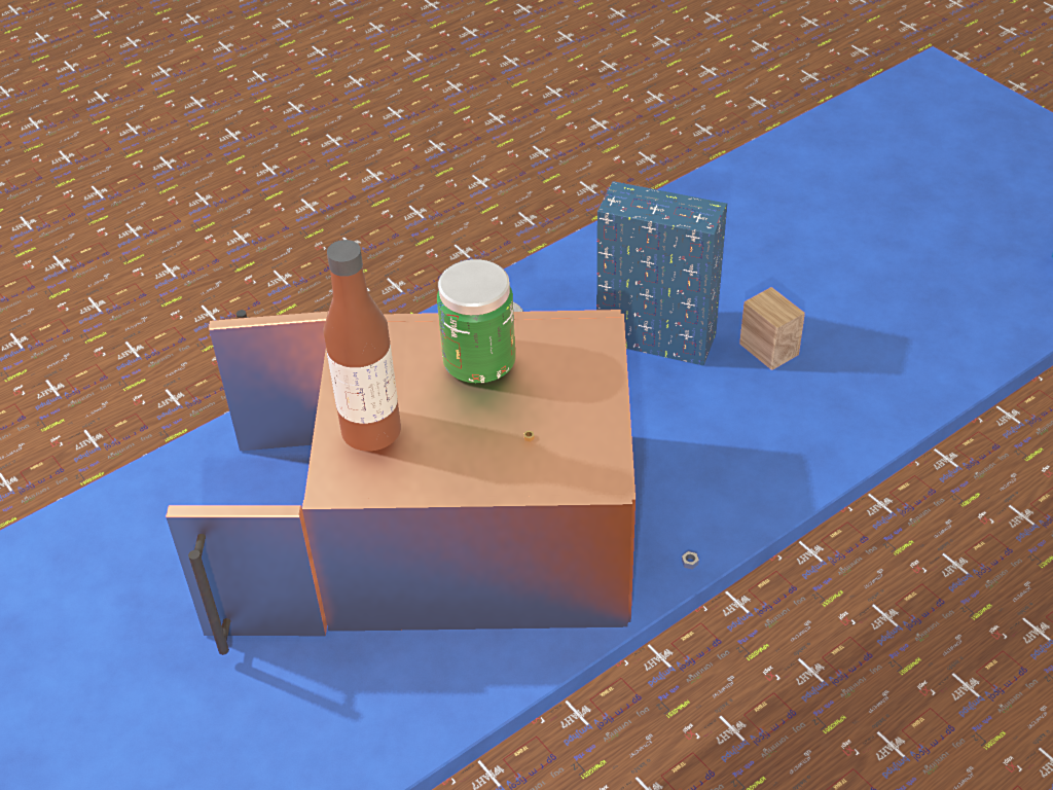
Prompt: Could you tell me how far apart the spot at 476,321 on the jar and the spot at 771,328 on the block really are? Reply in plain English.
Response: ~46 cm

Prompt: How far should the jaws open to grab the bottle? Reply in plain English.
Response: roughly 6 cm

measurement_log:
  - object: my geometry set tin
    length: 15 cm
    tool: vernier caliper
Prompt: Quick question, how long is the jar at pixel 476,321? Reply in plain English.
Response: Around 12 cm, longest side.

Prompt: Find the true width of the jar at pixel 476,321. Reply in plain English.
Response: Looks like 7 cm.

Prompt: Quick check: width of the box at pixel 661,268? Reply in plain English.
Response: The box at pixel 661,268: about 15 cm.

